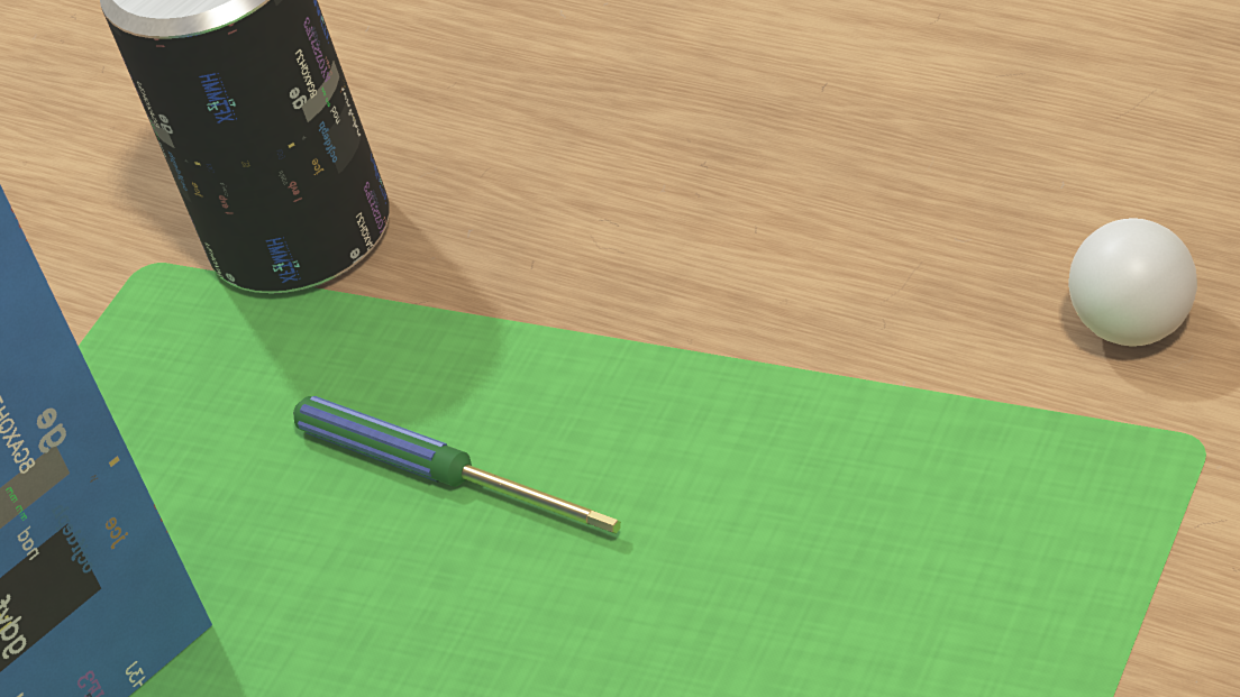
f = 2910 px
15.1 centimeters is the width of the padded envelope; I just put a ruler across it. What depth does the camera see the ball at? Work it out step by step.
Actual span ≈ 3.9 cm
Edges: (1069, 281), (1196, 281)
Span in the image = 1196 − 1069 = 127 px
Depth = focal length × actual span / span in the image = 2910 × 3.9 / 127 = 89.4 cm
